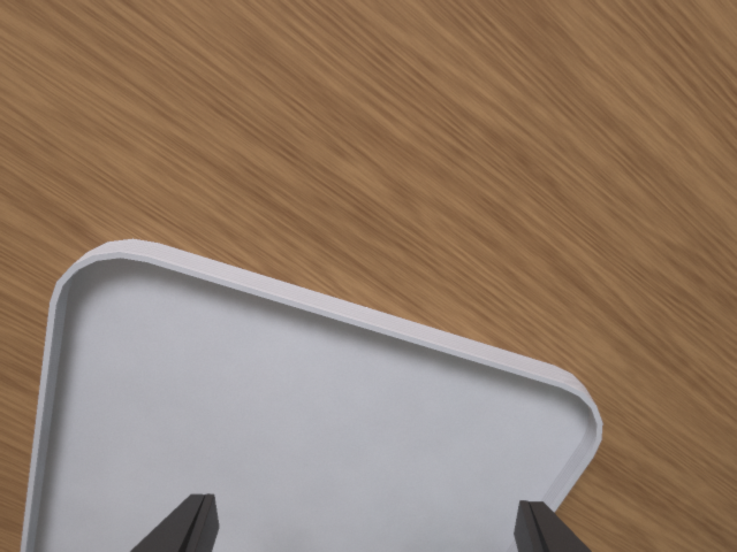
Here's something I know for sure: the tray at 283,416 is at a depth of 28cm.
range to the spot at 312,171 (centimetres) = 22.9
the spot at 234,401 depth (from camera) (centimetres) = 27.6
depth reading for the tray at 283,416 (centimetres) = 28
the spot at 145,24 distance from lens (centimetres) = 20.4
